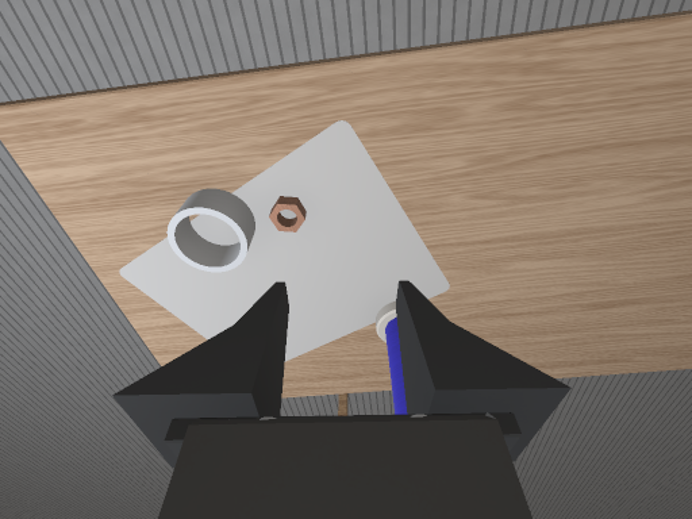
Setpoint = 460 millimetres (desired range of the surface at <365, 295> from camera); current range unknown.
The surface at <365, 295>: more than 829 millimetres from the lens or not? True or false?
false
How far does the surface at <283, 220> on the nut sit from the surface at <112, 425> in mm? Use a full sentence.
The surface at <283, 220> on the nut and the surface at <112, 425> are 2443 millimetres apart.
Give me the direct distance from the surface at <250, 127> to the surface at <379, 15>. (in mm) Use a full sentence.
Measured in 3D, the distance from the surface at <250, 127> to the surface at <379, 15> is 752 millimetres.
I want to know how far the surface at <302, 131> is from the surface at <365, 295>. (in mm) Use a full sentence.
Measured in 3D, the distance from the surface at <302, 131> to the surface at <365, 295> is 257 millimetres.
